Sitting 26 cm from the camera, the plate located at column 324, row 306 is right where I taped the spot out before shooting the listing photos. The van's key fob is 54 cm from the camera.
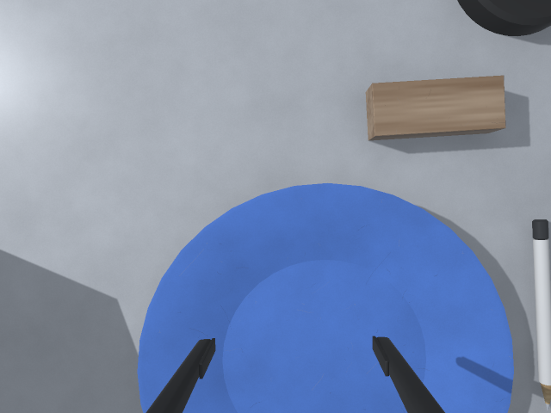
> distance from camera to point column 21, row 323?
Depth: 27.6 cm.
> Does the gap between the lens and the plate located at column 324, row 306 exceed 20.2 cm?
Yes.
